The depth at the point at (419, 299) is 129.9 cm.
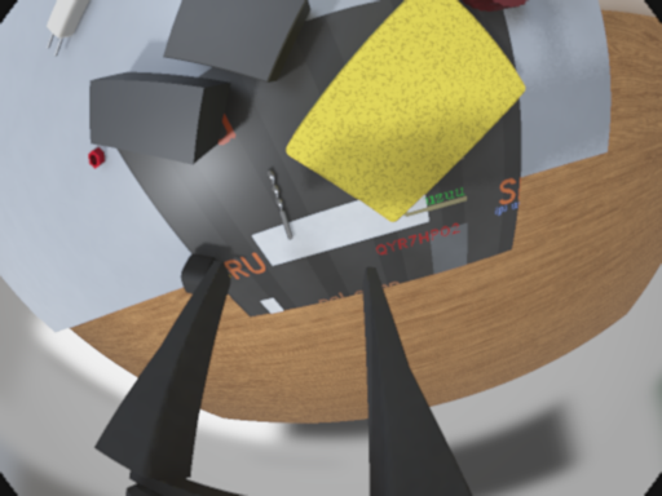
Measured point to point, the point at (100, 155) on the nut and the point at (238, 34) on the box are 15.6 cm apart.
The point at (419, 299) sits 129.9 cm from the camera.
